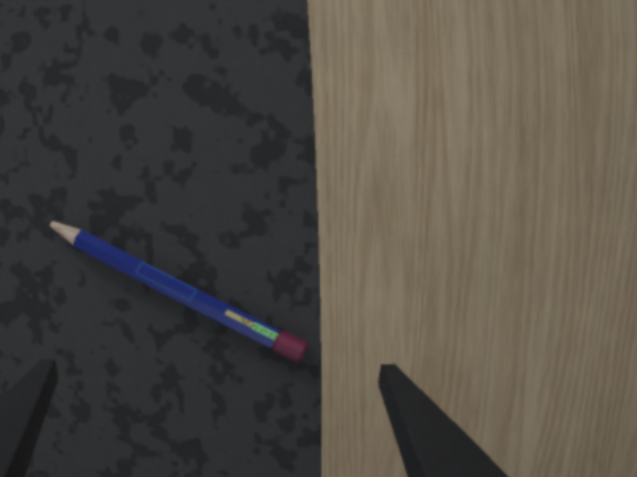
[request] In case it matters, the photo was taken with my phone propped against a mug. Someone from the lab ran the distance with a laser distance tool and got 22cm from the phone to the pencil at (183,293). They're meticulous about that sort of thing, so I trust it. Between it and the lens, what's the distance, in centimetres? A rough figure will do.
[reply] 22
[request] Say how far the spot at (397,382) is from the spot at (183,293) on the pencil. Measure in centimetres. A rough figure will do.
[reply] 9
